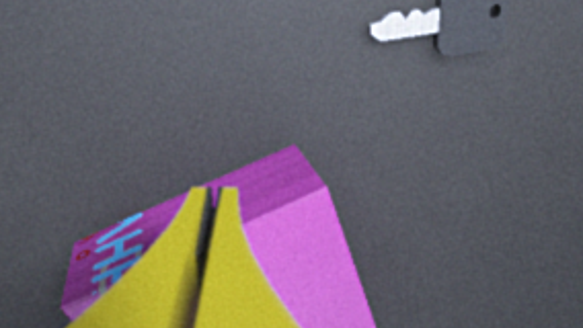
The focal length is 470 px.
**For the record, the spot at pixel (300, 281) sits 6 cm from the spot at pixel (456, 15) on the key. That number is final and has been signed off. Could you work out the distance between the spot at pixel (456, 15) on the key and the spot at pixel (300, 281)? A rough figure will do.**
6 cm

